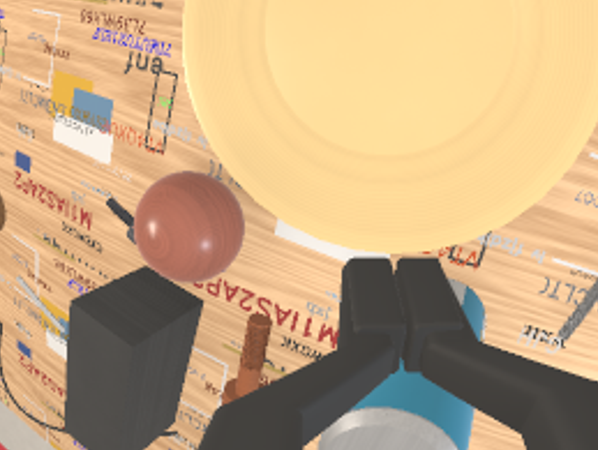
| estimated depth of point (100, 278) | 38 cm |
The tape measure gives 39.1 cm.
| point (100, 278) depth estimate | 39.1 cm |
